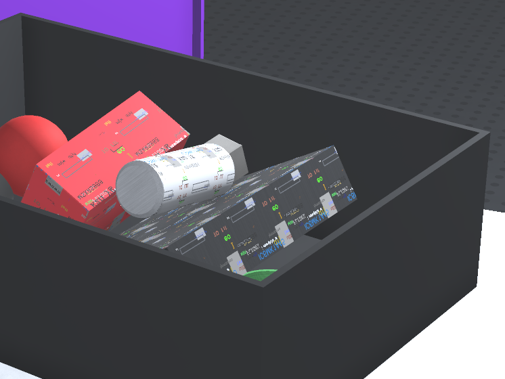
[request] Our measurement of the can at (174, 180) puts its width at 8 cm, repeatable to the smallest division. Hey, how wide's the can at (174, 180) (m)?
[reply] 0.08 m
